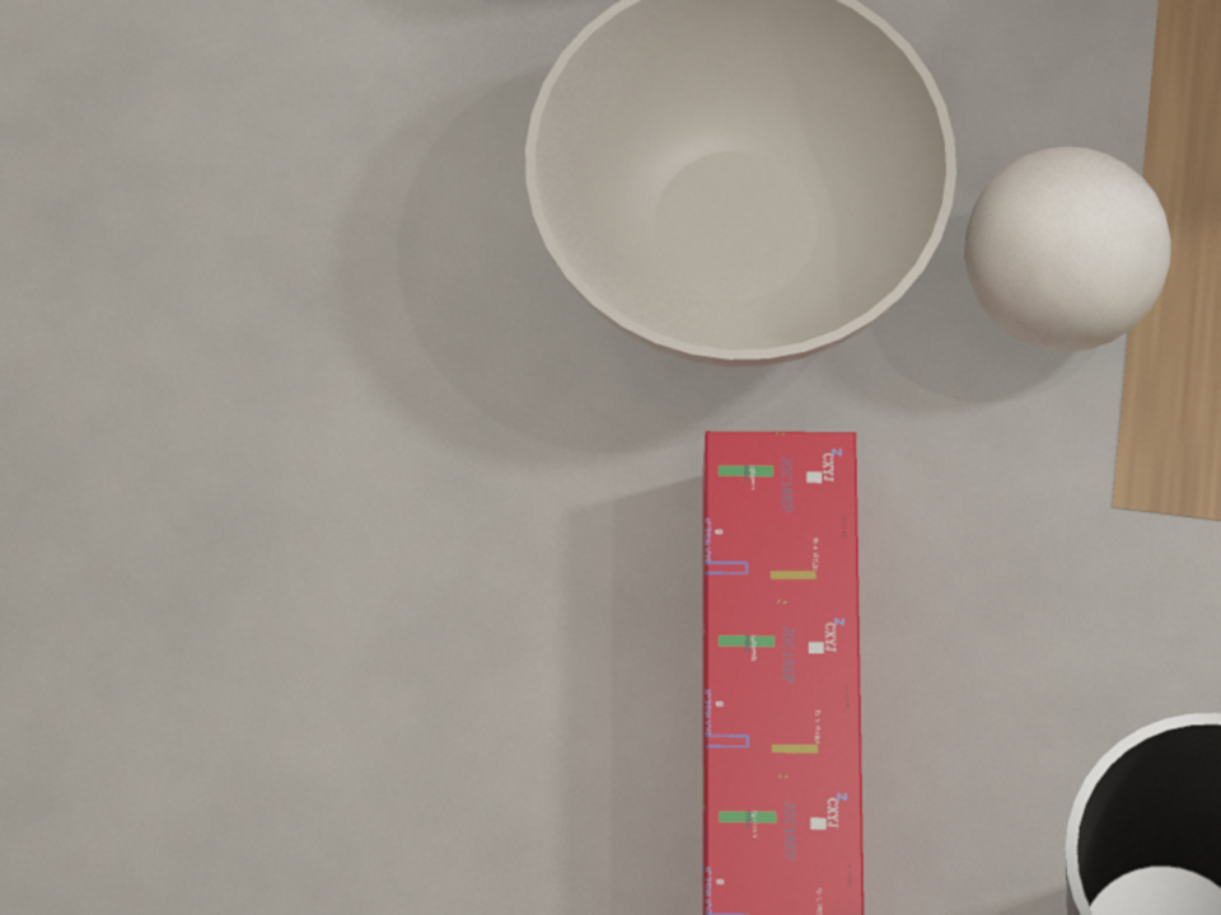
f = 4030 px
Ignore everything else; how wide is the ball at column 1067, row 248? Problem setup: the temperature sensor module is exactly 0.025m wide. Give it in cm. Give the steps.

Distance from the camera ≈ 122.1 cm
Endpoints: (995, 322), (1140, 177)
Span in the image = √((1140 − 995)² + (322 − 177)²) = 205 px
Real span = distance from the camera × span in the image / focal length = 122.1 × 205 / 4030 = 6.2 cm
